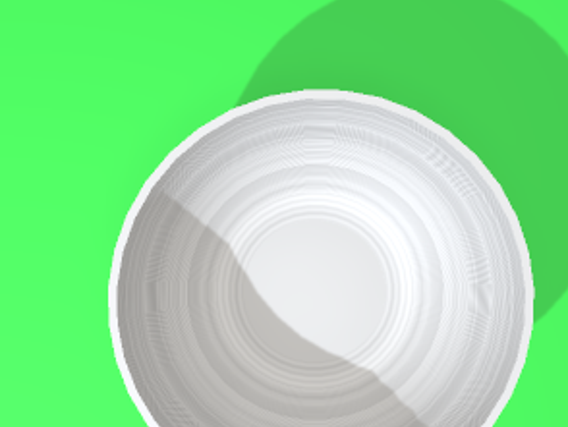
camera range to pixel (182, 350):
0.305 m
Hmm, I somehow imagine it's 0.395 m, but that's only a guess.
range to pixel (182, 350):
0.305 m
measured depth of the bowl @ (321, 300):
0.322 m
